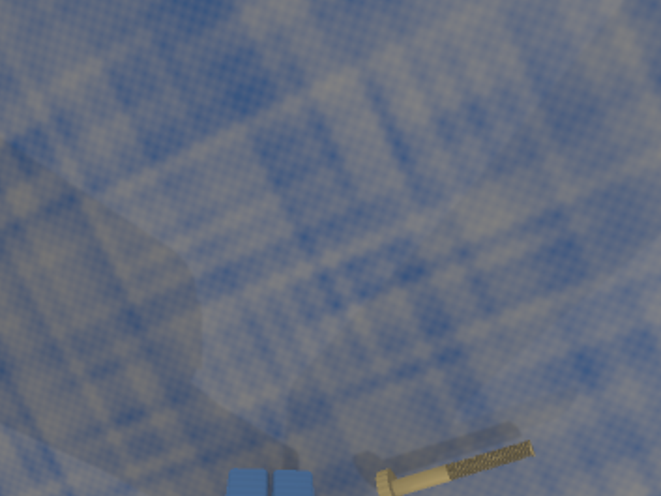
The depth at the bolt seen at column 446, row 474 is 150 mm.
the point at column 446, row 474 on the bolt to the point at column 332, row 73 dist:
75 mm
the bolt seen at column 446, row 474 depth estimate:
150 mm
